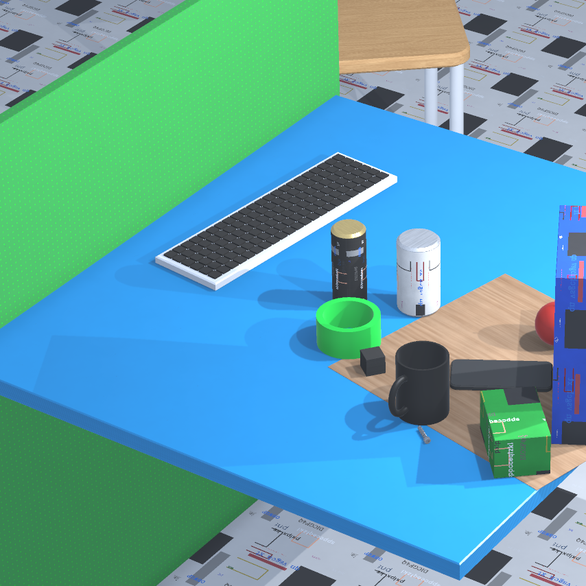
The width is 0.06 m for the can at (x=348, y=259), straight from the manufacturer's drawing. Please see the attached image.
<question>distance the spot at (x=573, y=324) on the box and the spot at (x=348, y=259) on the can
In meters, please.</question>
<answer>around 0.57 m</answer>
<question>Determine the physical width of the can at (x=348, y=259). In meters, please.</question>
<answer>0.06 m</answer>
